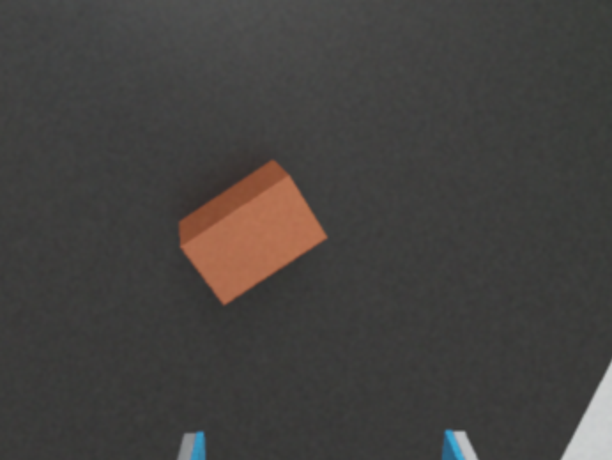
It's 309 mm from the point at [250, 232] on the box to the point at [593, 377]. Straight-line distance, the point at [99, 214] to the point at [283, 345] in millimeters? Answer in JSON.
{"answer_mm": 143}
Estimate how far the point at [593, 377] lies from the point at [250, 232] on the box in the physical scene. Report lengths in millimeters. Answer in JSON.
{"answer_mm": 309}
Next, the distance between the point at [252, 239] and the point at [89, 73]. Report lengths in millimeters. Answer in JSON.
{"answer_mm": 124}
